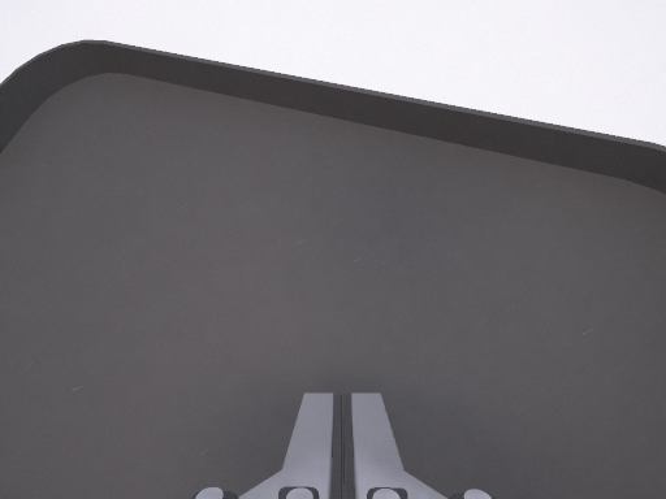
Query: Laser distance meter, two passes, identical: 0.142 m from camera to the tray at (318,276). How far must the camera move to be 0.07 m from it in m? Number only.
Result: 0.072
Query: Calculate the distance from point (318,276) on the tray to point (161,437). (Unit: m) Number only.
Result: 0.069
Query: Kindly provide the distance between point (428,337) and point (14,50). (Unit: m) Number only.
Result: 0.261
